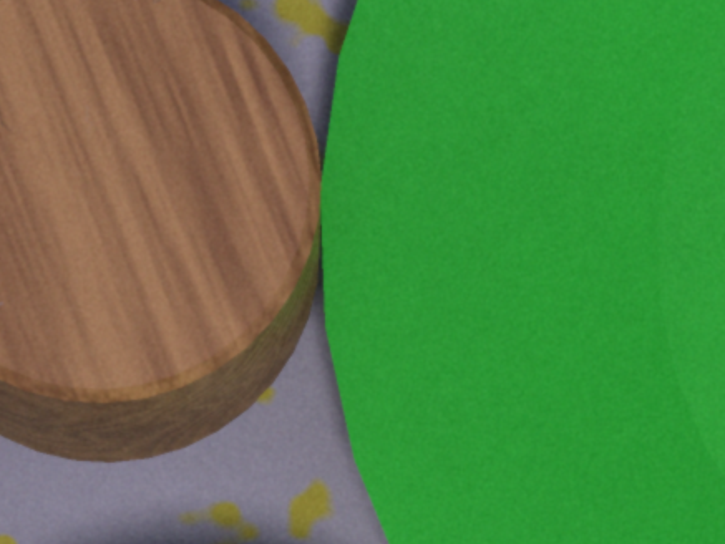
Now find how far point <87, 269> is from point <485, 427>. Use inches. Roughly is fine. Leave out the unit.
2
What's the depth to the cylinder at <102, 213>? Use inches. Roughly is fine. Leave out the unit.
41
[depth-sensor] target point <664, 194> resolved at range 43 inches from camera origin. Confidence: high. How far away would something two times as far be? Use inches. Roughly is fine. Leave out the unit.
86
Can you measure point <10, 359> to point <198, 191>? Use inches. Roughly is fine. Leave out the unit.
1
